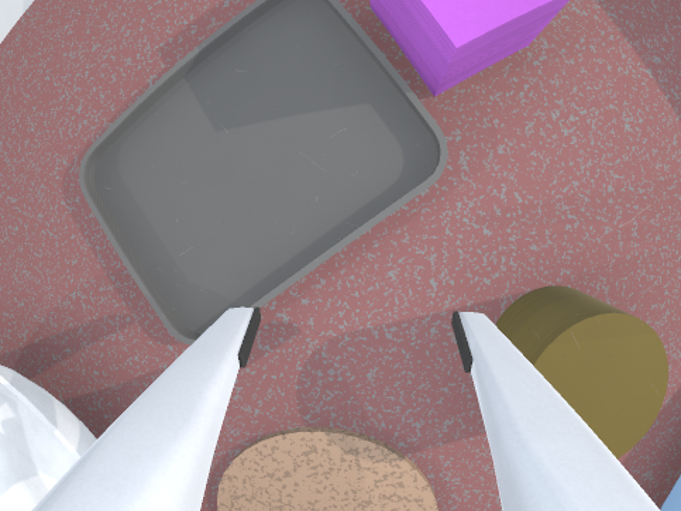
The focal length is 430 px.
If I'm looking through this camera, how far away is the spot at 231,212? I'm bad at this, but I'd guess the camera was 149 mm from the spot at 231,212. 152 mm.
